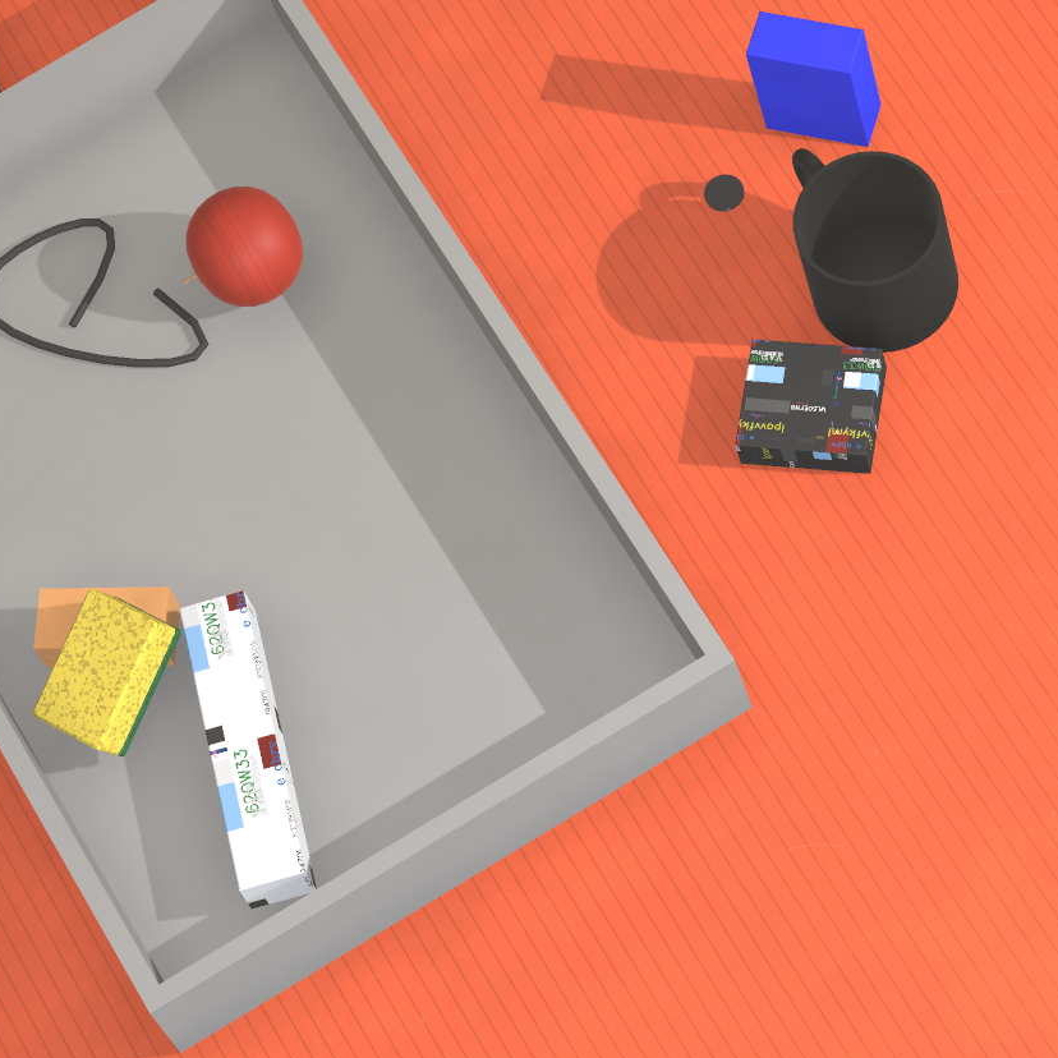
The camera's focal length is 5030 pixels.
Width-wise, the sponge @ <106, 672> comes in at 6 centimeters.
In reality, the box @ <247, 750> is 4 centimeters wide.
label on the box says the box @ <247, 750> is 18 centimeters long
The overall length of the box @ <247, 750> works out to 18 centimeters.
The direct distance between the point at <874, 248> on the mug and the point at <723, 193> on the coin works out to 10 centimeters.
